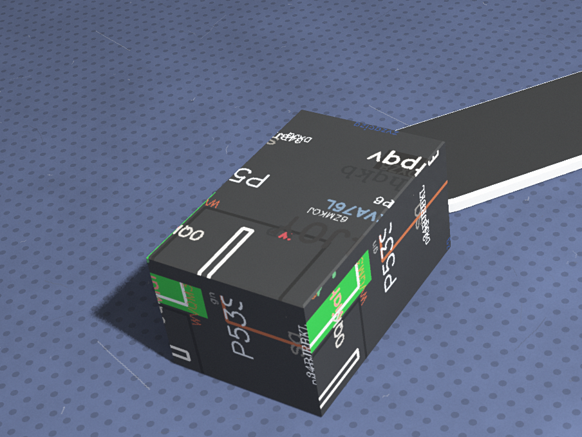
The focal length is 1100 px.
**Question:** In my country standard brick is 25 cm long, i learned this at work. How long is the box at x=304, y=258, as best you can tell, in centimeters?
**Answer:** 13.6

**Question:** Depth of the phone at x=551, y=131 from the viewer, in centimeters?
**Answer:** 58

